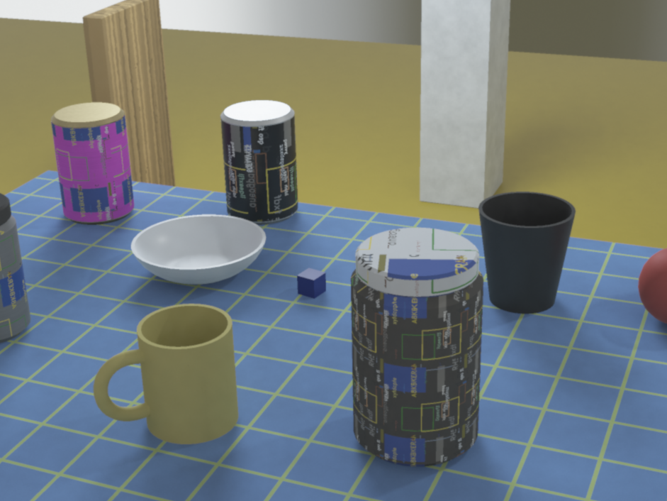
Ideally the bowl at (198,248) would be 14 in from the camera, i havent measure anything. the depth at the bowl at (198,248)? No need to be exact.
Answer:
42 in
